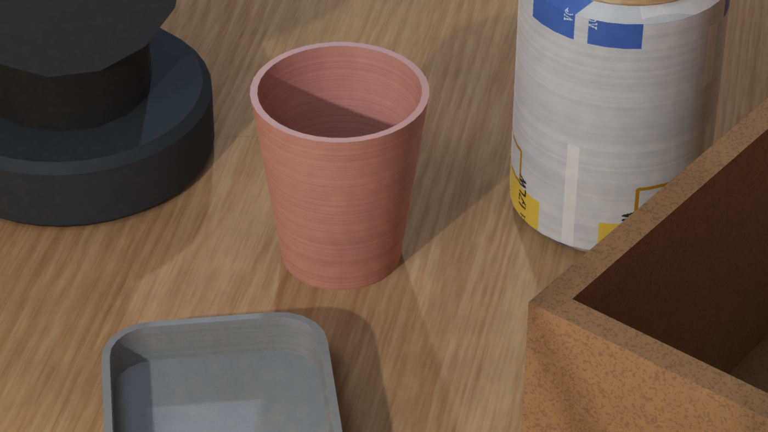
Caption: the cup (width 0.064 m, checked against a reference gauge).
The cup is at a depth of 0.887 m.
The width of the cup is 0.064 m.
